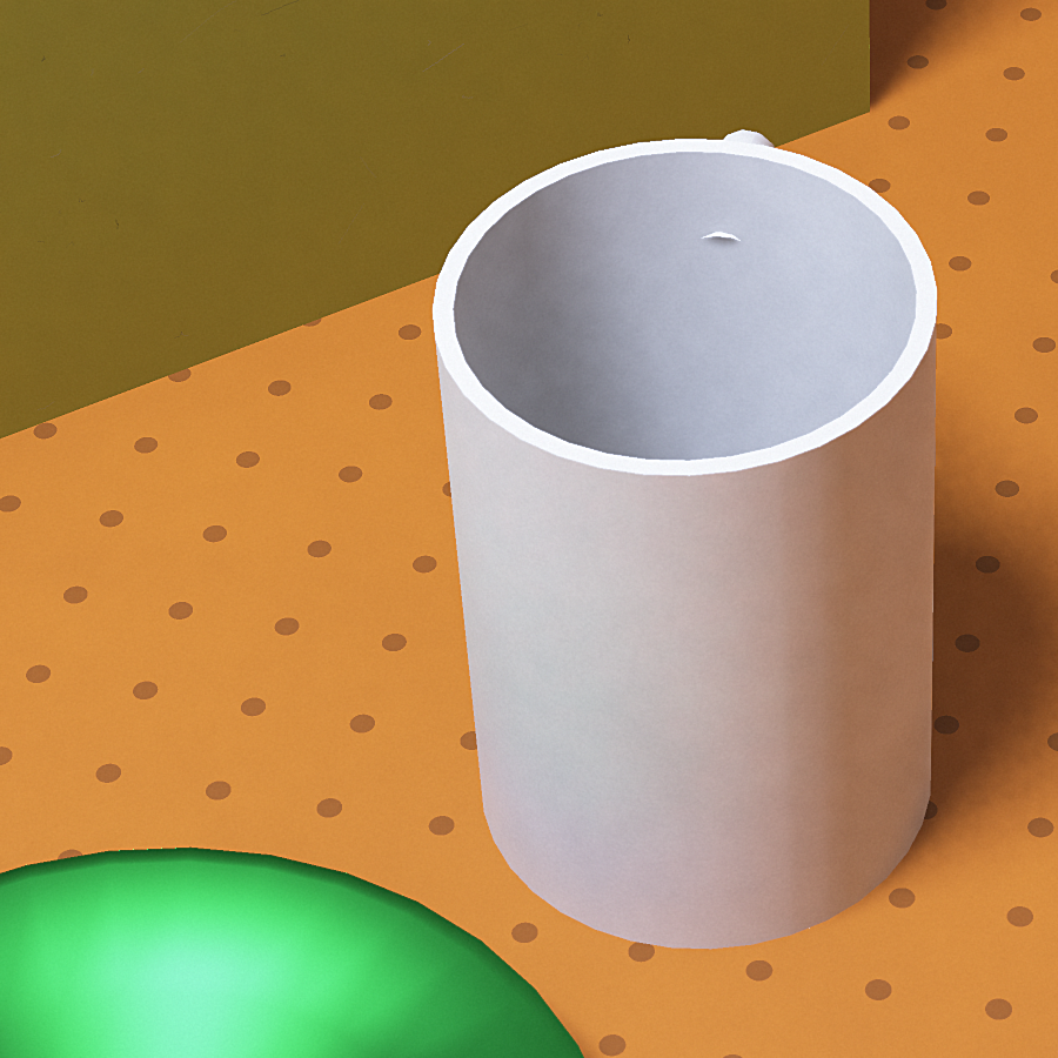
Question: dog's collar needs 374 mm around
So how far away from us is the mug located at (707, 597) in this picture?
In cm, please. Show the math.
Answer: True span ≈ 7.3 cm
Edges: (458, 566), (933, 518)
Span in pixels = √((933 − 458)² + (566 − 518)²) = 477 px
Focal length ≈ 4150 px
Distance from the camera = focal length × true span ÷ span in pixels = 4150 × 7.3 ÷ 477 = 63.5 cm
